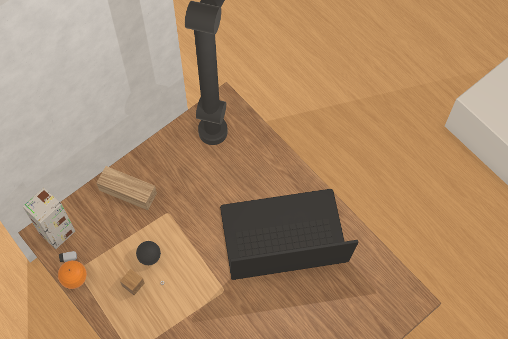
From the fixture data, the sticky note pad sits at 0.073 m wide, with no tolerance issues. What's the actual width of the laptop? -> 0.33 m
